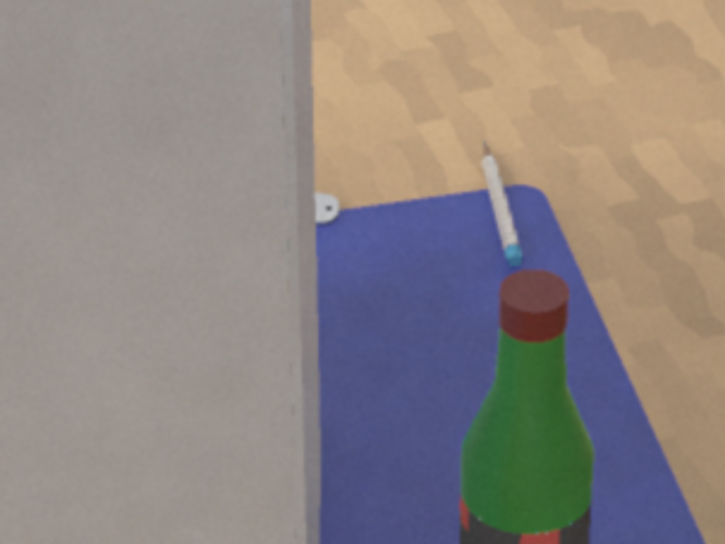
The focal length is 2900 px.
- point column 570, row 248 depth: 166.5 cm.
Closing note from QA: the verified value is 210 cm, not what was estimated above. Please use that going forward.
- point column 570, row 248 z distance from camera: 210 cm.
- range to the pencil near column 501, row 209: 211.5 cm.
